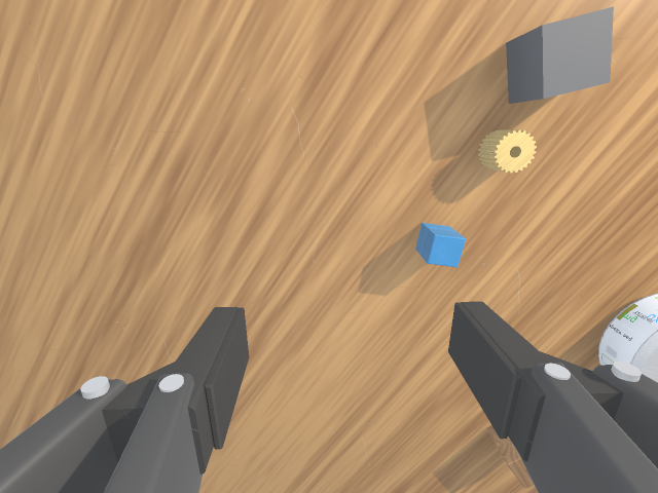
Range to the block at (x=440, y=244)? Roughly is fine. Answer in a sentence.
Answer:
The block at (x=440, y=244) is at a depth of 0.2 m.
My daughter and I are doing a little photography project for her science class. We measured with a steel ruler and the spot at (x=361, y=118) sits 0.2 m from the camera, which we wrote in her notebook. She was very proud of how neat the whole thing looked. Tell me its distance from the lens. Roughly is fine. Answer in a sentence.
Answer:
Seen from the camera, the spot at (x=361, y=118) lies at a depth of 0.2 m.
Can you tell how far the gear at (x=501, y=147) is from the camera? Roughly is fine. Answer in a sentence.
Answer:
The gear at (x=501, y=147) is at a depth of 0.19 m.
